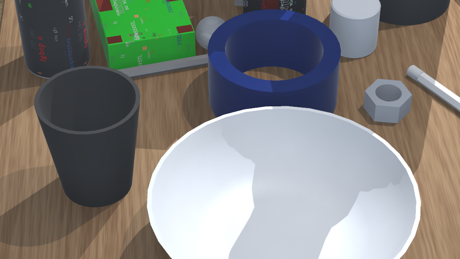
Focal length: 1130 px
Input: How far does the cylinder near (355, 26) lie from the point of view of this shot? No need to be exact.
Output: 92 centimetres
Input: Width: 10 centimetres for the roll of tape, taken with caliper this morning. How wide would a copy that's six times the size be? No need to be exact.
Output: 60 centimetres
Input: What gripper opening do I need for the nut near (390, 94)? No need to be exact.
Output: 4 centimetres
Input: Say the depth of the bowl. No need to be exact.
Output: 81 centimetres
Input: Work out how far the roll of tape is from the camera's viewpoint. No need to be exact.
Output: 91 centimetres
